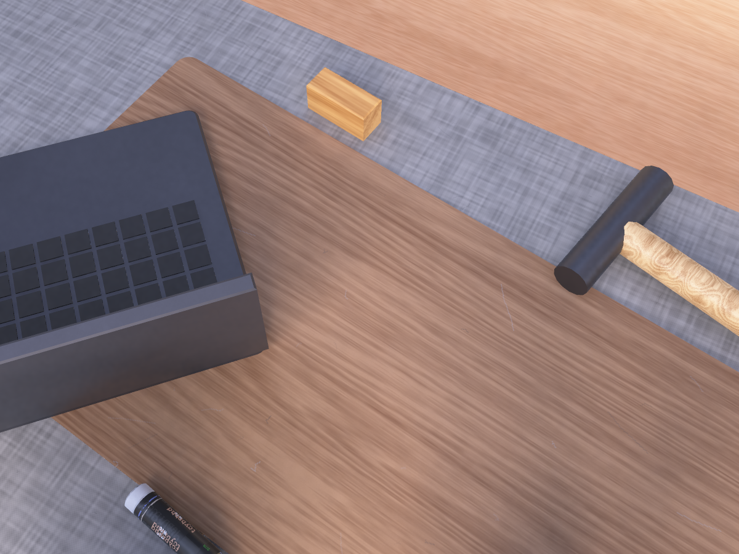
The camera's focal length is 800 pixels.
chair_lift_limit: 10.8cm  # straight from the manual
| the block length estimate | 6.1cm |
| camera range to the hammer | 54.5cm |
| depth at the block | 59.5cm |
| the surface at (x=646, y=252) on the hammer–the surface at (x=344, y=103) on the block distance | 24.1cm |
